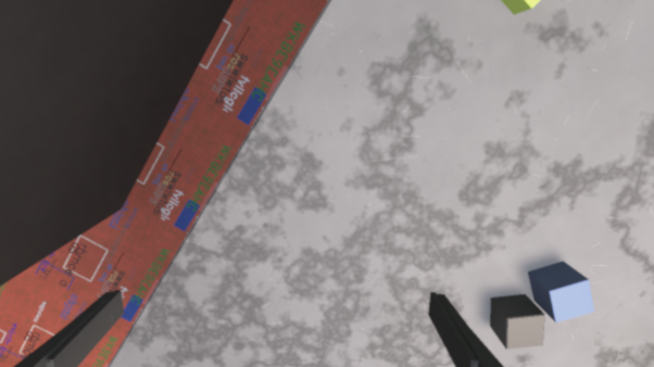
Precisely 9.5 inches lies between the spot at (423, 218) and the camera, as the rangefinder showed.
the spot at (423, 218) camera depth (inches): 9.5
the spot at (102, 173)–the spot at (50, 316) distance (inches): 22.5
